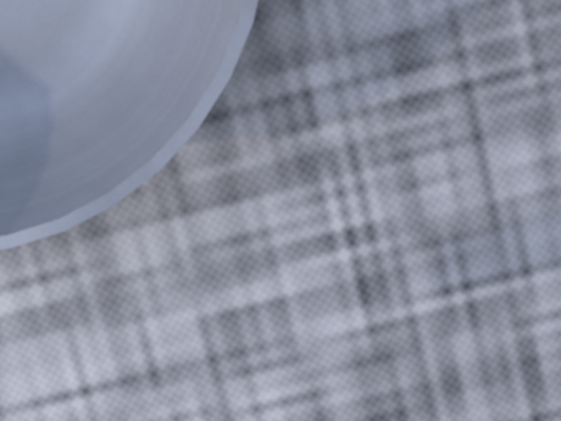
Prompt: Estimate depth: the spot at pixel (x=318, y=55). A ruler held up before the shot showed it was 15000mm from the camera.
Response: 15000mm can't be right. It looks like about 192mm.

